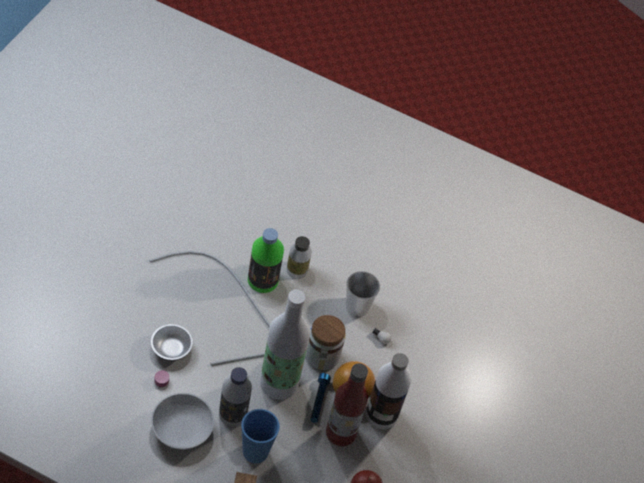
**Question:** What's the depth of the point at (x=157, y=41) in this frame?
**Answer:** about 9.8 feet

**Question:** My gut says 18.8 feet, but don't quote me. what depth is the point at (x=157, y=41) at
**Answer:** about 9.8 feet

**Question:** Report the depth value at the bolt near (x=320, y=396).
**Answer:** about 8.1 feet

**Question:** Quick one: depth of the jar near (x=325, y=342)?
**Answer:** about 8 feet

